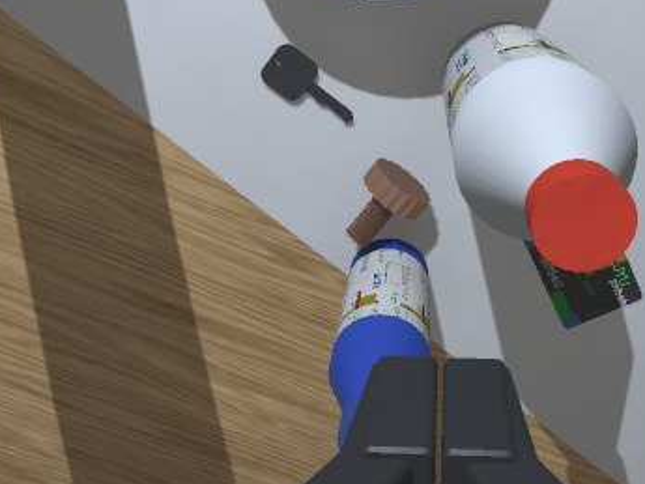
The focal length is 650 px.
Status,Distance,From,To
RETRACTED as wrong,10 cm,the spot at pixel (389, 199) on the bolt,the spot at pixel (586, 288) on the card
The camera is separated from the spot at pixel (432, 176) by 38 cm.
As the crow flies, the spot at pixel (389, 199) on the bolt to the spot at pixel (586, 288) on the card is 15 cm.
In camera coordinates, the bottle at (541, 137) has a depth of 19 cm.
